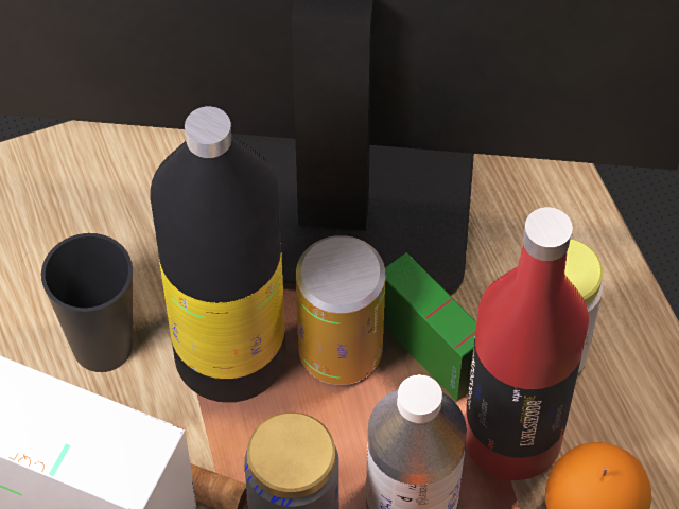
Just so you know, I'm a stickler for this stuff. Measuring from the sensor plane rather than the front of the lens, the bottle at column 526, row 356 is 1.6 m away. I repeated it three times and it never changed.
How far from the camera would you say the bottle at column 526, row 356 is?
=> 1.6 m
